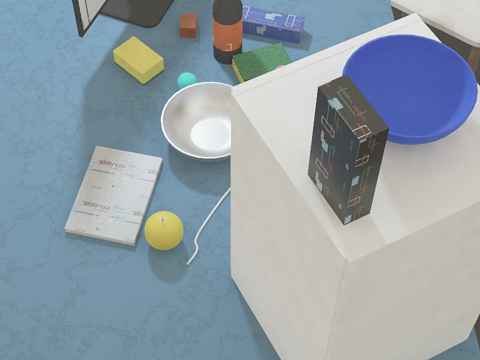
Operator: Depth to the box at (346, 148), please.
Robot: 1030 millimeters.
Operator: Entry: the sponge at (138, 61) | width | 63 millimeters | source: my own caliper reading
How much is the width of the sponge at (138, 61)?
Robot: 63 millimeters wide.
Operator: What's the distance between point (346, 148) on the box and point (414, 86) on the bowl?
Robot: I get 241 millimeters.
